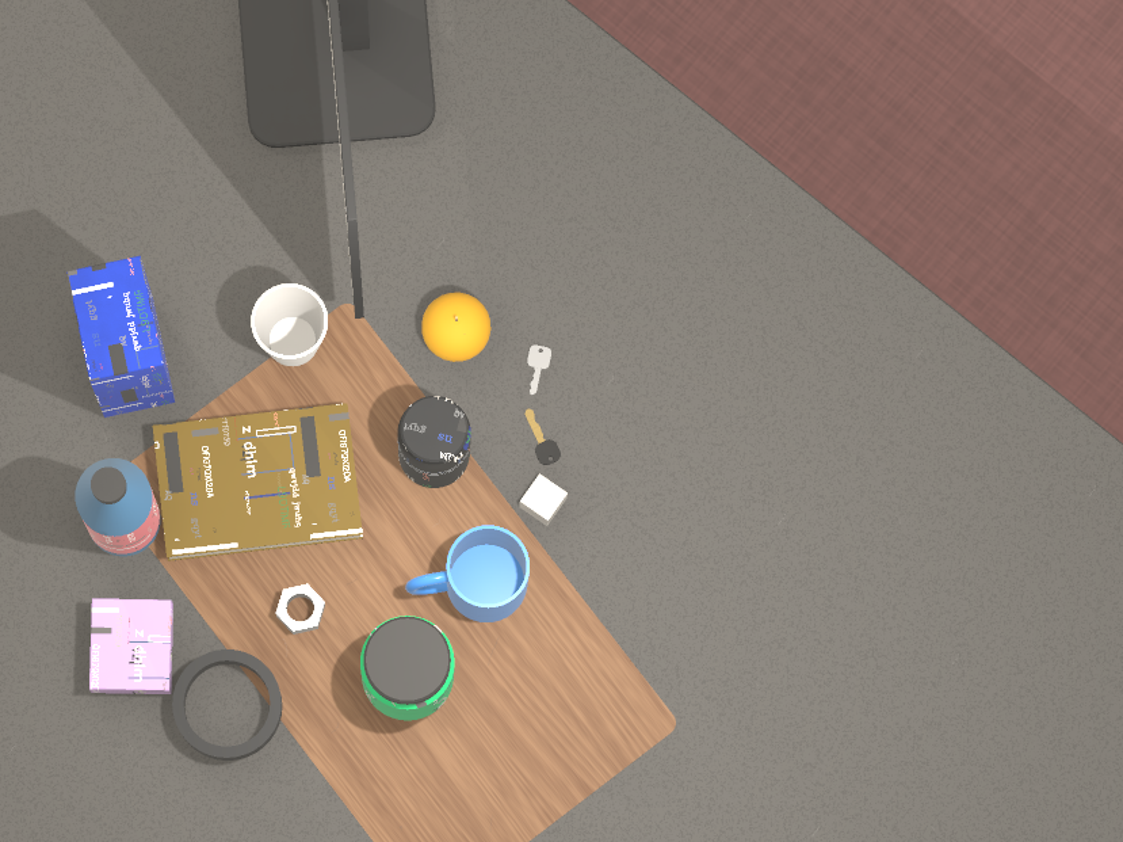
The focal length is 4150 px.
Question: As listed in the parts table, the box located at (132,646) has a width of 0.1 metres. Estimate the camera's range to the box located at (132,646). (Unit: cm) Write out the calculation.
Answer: Real size ≈ 10.0 cm (your figure)
Endpoints: (91, 645), (171, 647)
Apparent size = √((171 - 91)² + (647 - 645)²) = 80 px
Depth = focal length · real size / apparent size = 4150 · 10.0 / 80 = 518.8 cm
